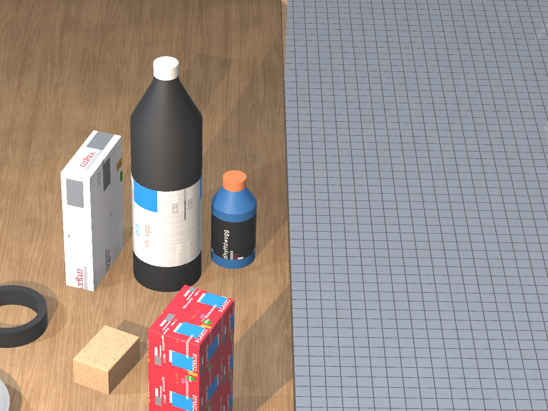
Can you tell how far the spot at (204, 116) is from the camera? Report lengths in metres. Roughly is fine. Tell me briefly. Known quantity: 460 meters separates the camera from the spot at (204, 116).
460 meters can't be right. It looks like about 2.5 meters.
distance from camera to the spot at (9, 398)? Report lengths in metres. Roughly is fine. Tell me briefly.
It's about 2 meters away.
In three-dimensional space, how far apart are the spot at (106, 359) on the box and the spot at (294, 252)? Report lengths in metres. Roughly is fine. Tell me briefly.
About 1.3 meters apart.
